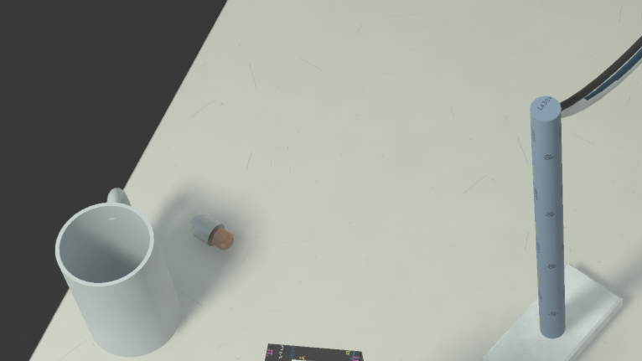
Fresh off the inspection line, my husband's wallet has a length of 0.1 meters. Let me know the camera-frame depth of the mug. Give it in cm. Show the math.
Actual span ≈ 12.6 cm
Edges: (87, 208), (153, 350)
Span in pixels = √((153 - 87)² + (350 - 208)²) = 157 px
Focal length ≈ 1880 px
Depth = focal length · actual span / span in pixels = 1880 · 12.6 / 157 = 150.9 cm
